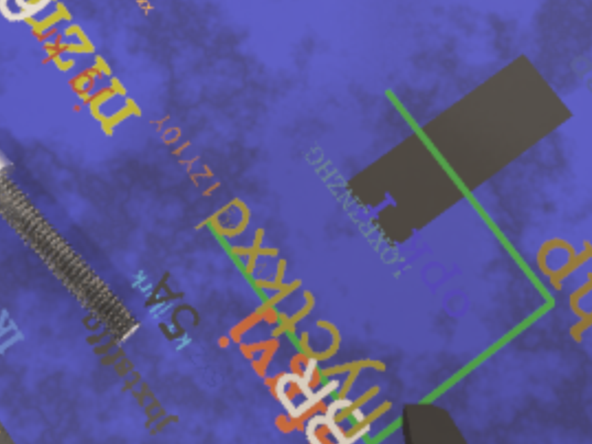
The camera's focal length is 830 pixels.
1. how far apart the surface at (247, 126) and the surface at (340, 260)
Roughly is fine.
5 cm.
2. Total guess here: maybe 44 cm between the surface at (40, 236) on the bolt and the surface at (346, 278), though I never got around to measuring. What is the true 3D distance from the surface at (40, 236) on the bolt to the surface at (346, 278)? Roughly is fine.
9 cm.
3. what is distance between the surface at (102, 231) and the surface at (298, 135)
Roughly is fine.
7 cm.
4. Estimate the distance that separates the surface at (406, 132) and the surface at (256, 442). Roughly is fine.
10 cm.
